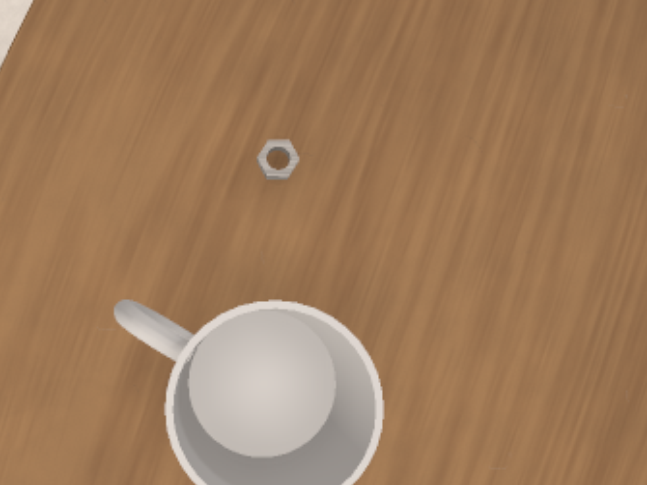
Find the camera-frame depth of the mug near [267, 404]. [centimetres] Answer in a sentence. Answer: Seen from the camera, the mug near [267, 404] lies at a depth of 39 centimetres.
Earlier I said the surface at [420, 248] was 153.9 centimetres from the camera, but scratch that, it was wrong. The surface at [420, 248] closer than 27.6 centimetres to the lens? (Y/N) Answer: N
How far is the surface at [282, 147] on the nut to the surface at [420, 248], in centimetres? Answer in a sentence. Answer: As the crow flies, the surface at [282, 147] on the nut to the surface at [420, 248] is 9.1 centimetres.
